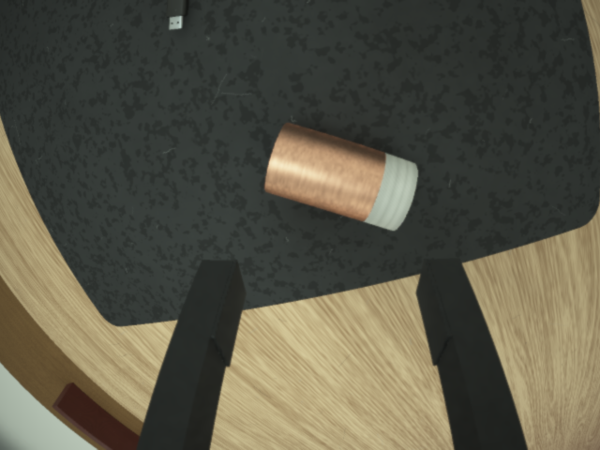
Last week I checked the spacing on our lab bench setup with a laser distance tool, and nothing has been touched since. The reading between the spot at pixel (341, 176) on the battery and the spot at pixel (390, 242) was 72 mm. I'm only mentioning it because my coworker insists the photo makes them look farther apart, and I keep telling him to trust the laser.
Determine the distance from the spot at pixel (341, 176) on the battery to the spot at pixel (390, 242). 72 mm
